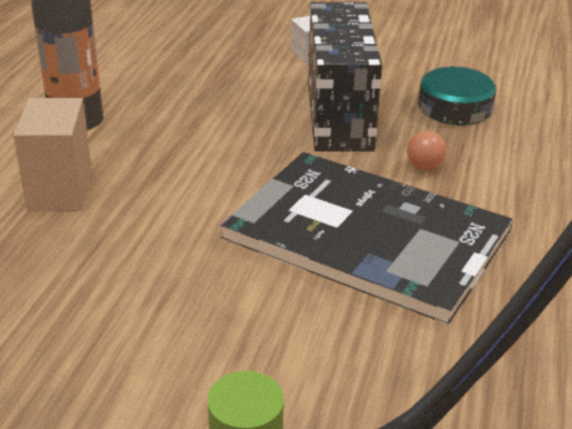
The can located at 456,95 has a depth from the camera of 987 millimetres.
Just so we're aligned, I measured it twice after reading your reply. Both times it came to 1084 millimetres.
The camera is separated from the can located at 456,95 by 1084 millimetres.
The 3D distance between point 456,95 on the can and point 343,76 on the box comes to 170 millimetres.
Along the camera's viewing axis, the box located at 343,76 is 990 millimetres out.
